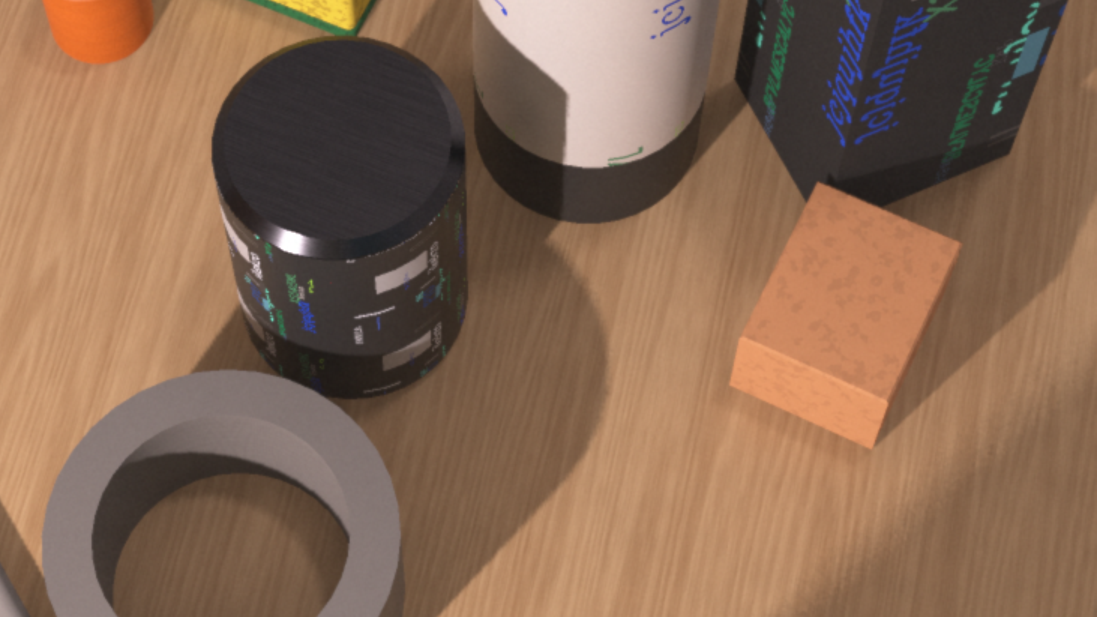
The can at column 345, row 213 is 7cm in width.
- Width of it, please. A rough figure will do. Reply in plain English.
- Edge to edge, the can at column 345, row 213 spans 7cm.
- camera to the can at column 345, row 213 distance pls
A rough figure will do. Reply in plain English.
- The depth of the can at column 345, row 213 is 71cm.
